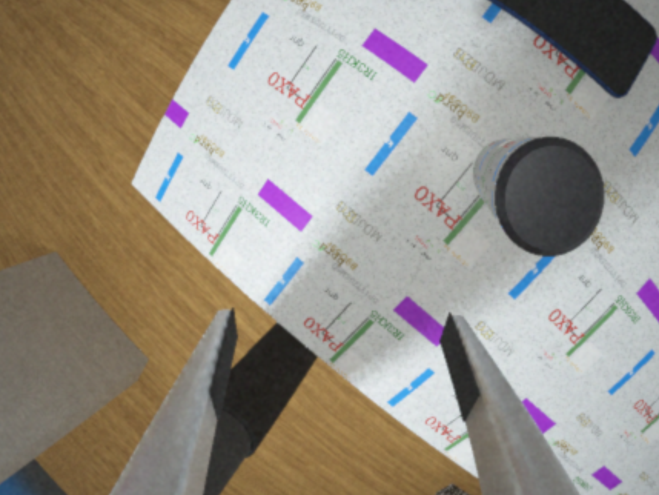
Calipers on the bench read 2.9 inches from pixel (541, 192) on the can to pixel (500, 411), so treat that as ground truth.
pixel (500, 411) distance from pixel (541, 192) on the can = 2.9 inches
